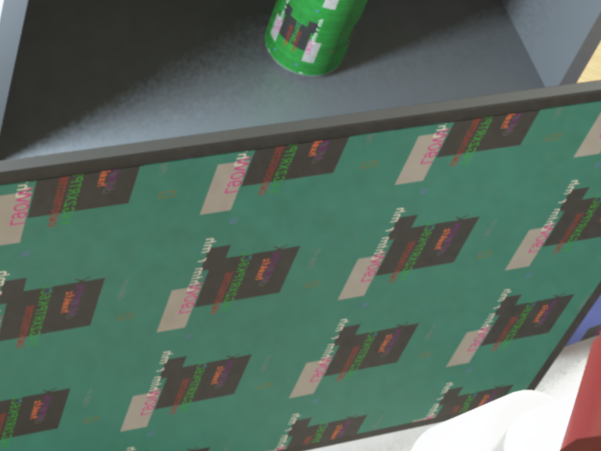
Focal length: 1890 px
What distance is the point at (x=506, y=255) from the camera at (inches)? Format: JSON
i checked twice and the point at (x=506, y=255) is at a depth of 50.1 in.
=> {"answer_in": 50.1}
